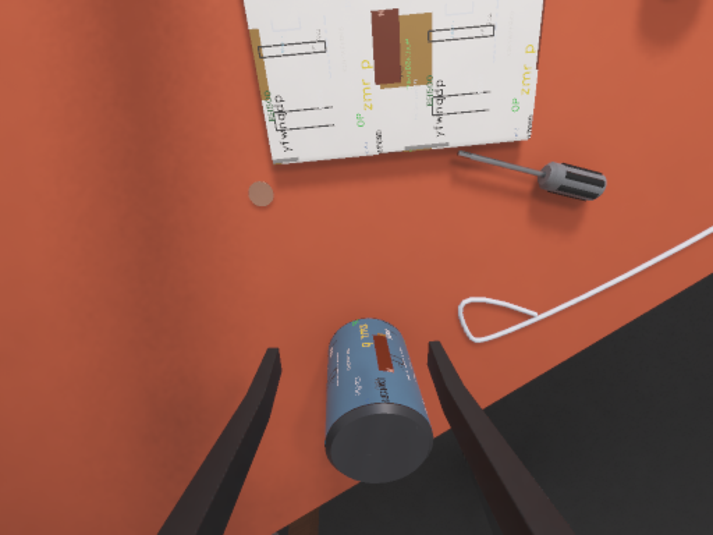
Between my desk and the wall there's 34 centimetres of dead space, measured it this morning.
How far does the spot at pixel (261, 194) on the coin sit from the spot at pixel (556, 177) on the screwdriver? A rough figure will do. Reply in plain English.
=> Looks like 22 centimetres.
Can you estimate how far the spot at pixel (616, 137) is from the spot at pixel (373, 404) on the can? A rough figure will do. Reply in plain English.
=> It comes to 27 centimetres.
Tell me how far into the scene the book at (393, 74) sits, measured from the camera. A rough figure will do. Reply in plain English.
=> 22 centimetres from the camera.
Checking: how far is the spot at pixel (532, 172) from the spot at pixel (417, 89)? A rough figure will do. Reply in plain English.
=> Roughly 11 centimetres.
